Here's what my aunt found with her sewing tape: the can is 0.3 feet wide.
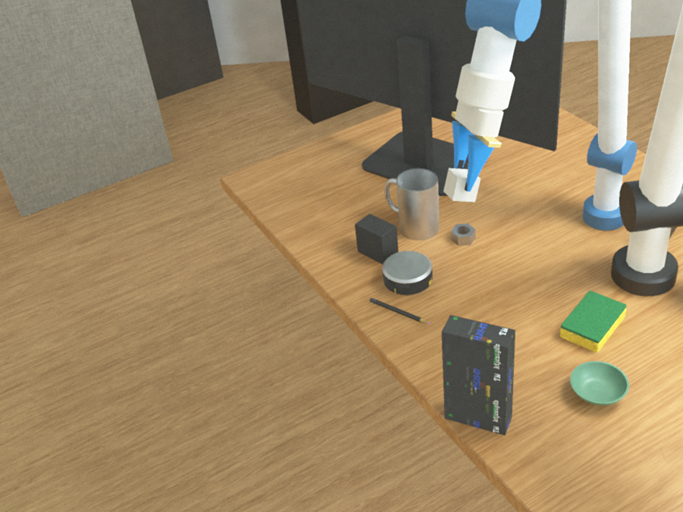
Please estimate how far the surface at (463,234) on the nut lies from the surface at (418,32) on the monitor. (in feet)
1.4 feet
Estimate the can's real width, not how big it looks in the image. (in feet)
0.3 feet
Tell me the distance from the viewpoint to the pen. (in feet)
5 feet
